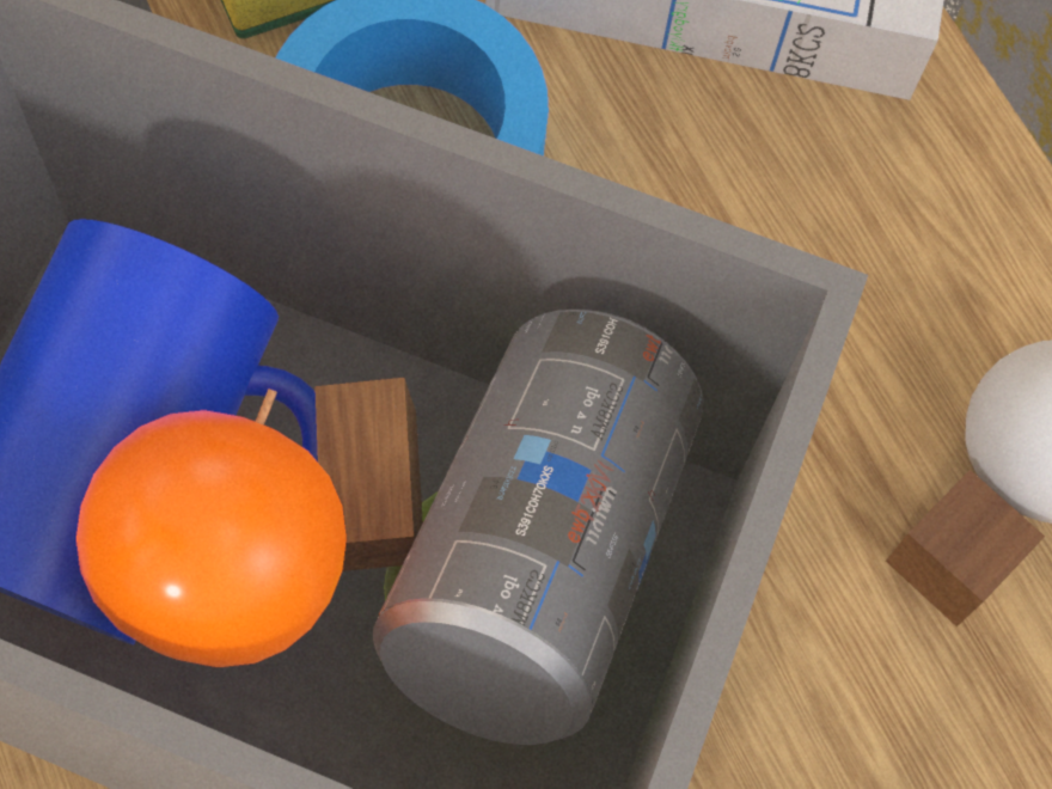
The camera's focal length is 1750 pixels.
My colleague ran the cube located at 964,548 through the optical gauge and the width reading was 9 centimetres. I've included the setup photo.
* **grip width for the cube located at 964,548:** 9 centimetres
